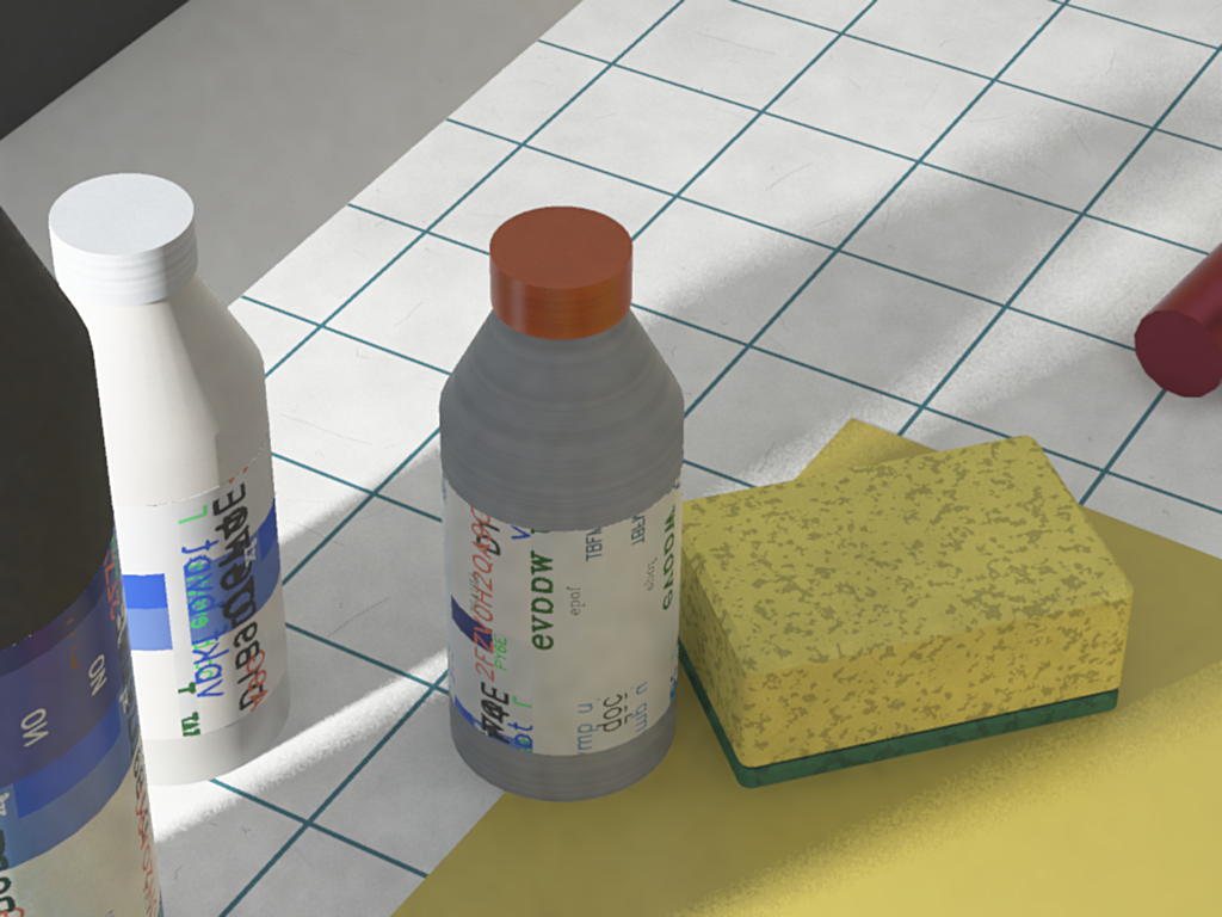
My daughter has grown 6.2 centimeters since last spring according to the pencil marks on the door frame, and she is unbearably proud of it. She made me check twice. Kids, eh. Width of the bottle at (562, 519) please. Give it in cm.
Around 5.2 centimeters
